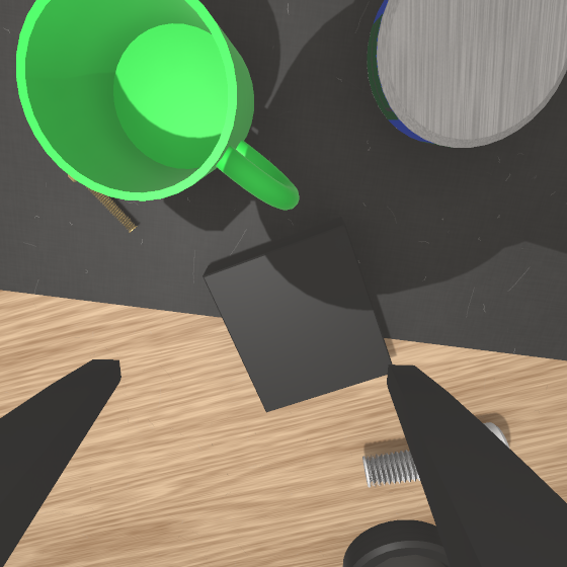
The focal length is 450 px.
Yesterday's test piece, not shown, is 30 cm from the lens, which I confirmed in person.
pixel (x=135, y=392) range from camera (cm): 29.3
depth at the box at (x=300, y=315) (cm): 25
